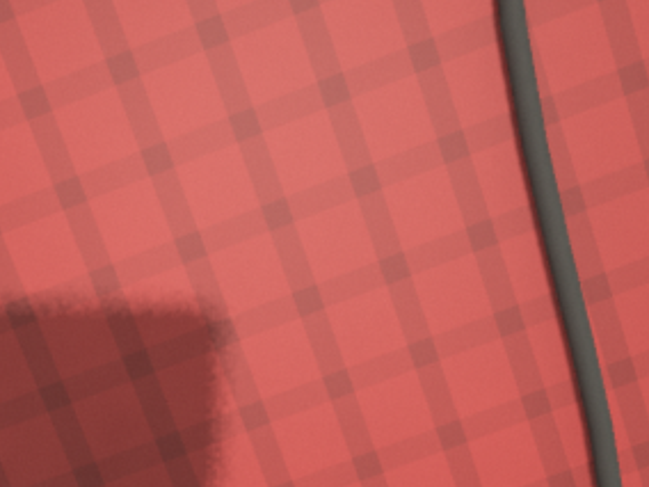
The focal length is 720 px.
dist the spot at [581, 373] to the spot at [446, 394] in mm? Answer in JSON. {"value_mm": 27}
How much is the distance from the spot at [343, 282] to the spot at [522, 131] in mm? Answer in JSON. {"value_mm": 45}
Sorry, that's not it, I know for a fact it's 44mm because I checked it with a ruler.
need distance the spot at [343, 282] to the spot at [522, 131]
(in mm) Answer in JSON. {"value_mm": 44}
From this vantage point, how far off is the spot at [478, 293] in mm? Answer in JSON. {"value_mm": 153}
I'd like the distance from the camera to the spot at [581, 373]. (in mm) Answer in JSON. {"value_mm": 153}
